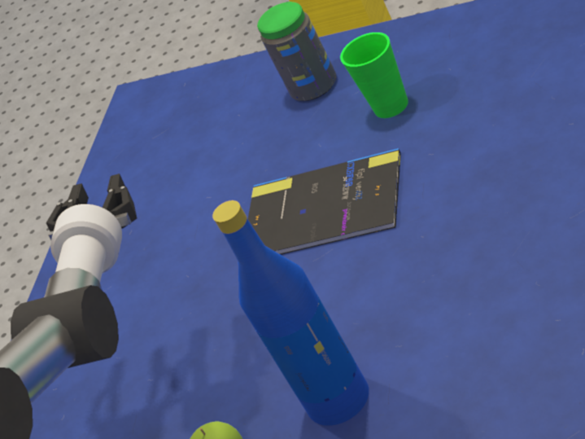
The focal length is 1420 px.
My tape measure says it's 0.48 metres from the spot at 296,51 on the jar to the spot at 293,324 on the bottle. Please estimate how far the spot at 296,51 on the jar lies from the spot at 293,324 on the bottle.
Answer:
0.48 metres
